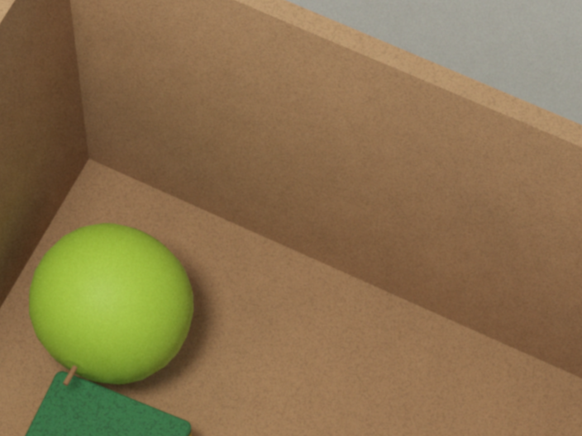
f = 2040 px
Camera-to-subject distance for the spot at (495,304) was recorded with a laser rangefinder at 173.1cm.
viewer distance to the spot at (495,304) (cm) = 173.1
